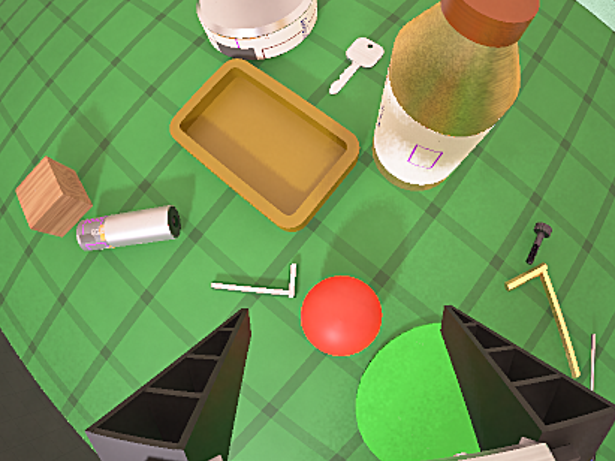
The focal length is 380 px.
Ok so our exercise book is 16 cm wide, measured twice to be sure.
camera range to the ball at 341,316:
17.6 cm
